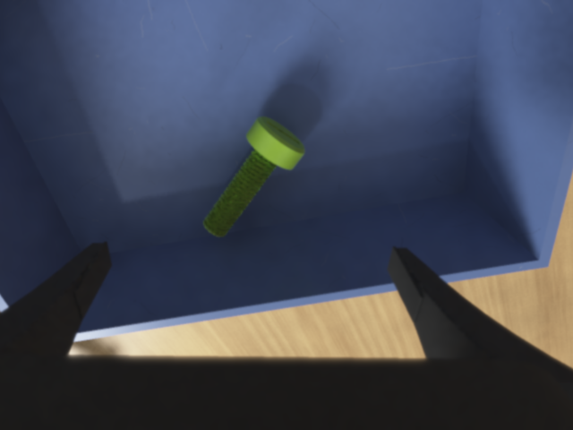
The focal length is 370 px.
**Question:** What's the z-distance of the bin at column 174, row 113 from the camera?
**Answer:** Depth: 14.8 cm.

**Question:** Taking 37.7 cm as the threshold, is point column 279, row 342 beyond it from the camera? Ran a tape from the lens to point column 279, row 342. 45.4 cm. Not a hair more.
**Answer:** yes

